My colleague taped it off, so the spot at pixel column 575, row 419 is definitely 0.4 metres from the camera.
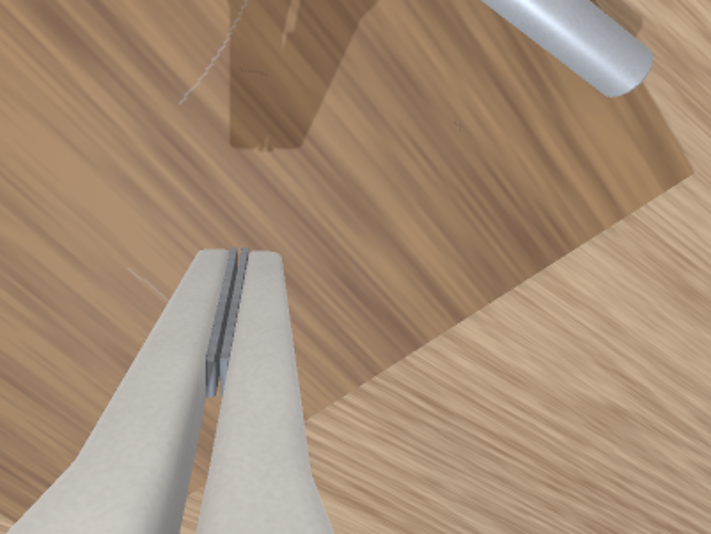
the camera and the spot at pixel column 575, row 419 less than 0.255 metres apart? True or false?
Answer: False
